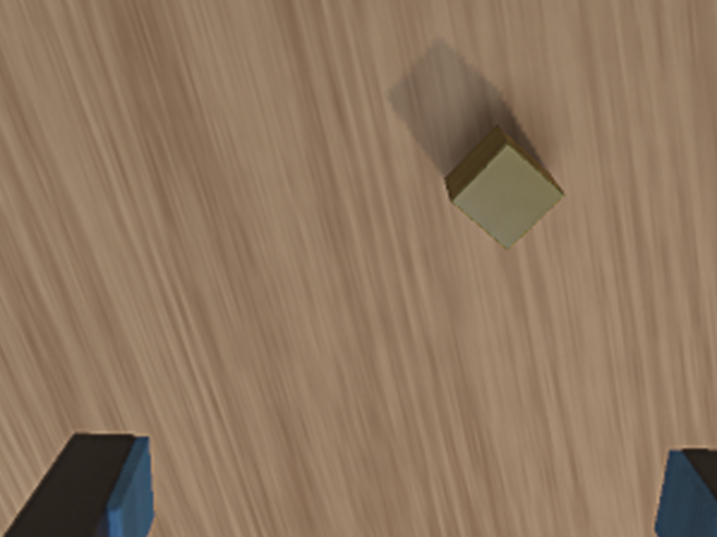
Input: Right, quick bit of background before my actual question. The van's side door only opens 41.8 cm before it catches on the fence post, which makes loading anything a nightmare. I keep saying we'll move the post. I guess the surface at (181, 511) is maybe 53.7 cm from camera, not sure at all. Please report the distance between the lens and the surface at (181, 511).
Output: I'd estimate 27.8 cm.
